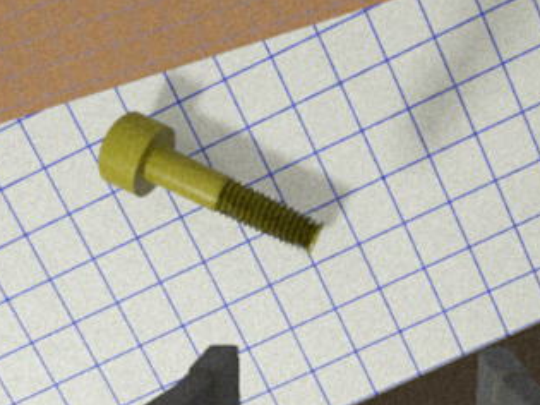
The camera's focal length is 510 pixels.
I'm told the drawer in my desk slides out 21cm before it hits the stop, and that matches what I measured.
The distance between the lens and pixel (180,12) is 28.3cm.
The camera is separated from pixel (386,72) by 26.6cm.
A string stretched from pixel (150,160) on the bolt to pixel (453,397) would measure 66.9cm.
